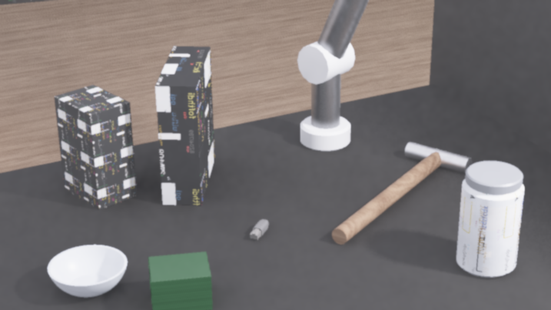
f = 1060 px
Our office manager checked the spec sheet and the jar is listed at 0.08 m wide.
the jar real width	0.08 m
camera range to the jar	1.41 m
